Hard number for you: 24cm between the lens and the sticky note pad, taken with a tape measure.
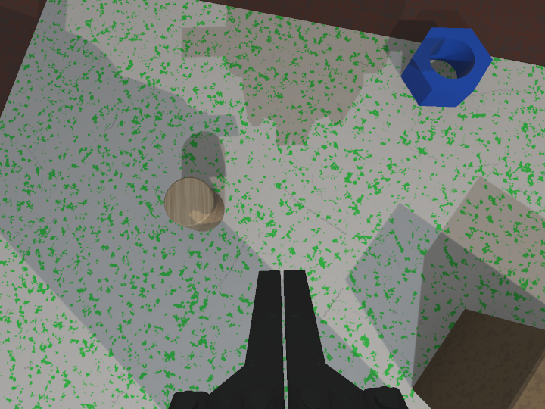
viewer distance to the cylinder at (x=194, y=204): 17.3cm
